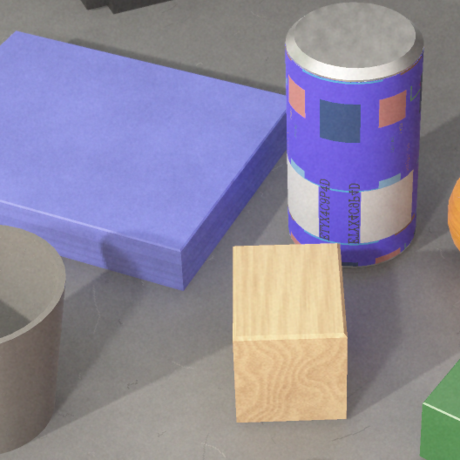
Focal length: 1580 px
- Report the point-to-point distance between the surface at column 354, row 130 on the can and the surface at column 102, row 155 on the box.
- Around 158 millimeters.
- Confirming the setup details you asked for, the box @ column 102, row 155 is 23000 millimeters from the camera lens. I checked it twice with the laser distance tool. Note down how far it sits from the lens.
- Roughly 832 millimeters. The 23000 millimeters figure must have the wrong number or unit.
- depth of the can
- Around 745 millimeters.
